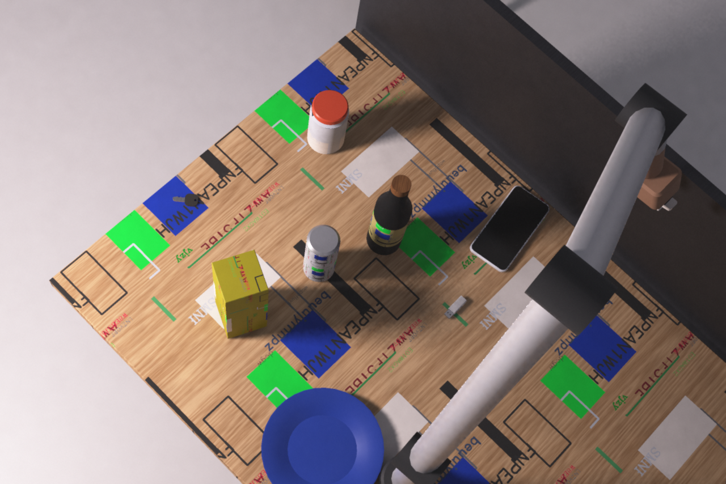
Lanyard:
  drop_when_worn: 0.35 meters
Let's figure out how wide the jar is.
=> 0.06 meters
